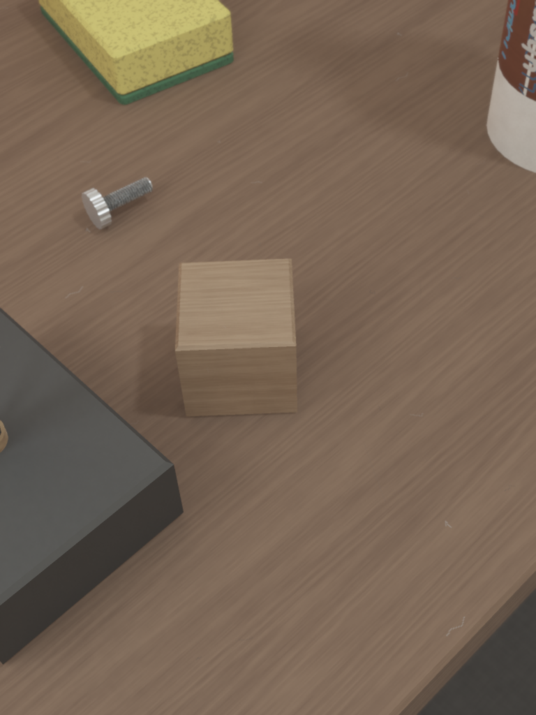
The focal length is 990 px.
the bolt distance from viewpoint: 473 mm
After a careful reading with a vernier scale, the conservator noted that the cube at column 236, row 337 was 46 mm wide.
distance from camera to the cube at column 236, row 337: 378 mm
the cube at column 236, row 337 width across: 46 mm
